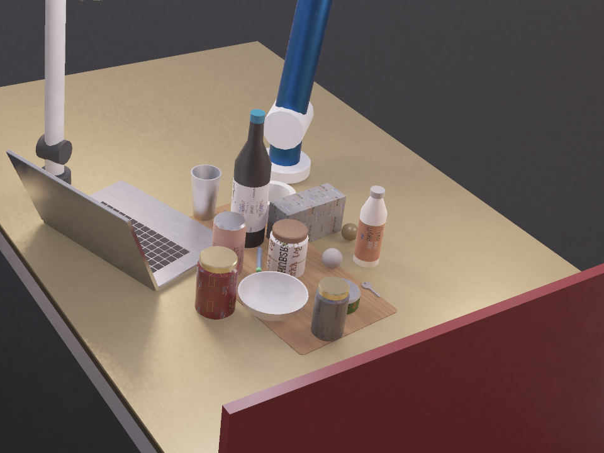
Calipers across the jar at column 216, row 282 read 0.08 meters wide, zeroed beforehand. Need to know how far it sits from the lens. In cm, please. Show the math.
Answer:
True size = 8.0 cm (given)
Edge pixels: (196, 281), (236, 284)
Apparent size = sqrt((236 - 196)**2 + (284 - 281)**2) = 40 px
Focal length ~ 1030 px
Distance from the camera = focal length * true size / apparent size = 1030 * 8.0 / 40 = 206.0 cm
